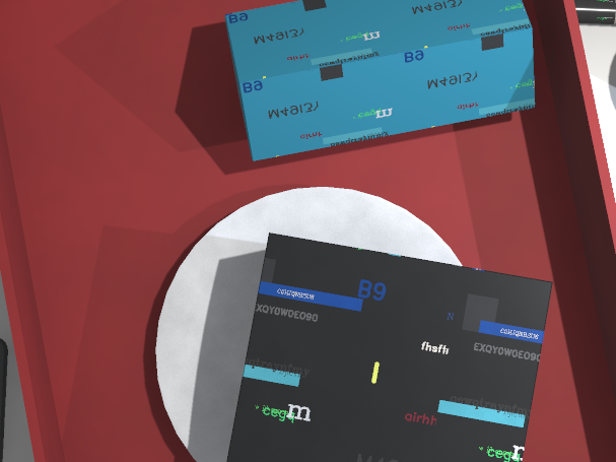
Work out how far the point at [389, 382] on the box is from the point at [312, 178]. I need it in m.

0.19 meters

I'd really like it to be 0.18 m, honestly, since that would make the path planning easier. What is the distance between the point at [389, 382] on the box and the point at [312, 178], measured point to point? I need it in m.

0.19 meters

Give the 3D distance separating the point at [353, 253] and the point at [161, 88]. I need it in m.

0.21 meters

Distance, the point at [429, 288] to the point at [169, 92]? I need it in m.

0.25 meters

